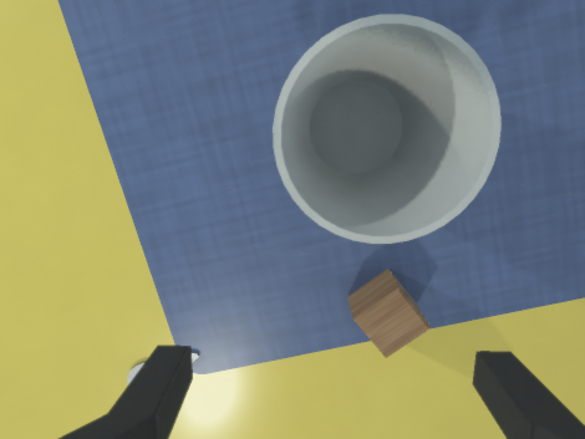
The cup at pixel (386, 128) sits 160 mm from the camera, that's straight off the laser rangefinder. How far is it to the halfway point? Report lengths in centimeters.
8
